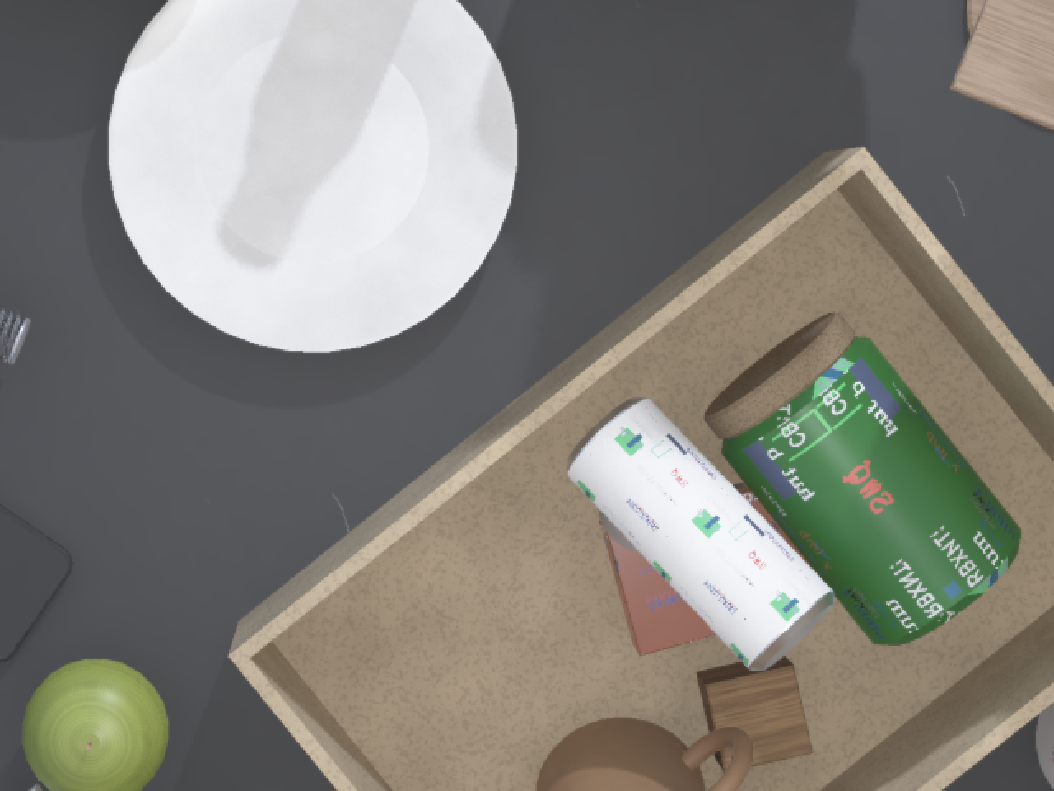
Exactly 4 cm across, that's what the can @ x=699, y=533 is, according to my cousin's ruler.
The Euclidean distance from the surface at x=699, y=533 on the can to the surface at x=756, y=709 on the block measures 11 cm.
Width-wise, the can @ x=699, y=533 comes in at 4 cm.
